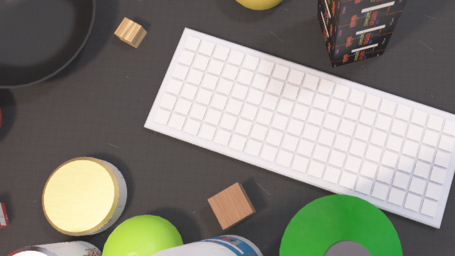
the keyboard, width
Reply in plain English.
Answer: Around 12.8 cm, I'd say.
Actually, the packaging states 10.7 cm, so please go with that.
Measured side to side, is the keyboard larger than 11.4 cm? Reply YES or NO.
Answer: NO
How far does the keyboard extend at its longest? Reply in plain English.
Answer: It's 29.7 cm long.
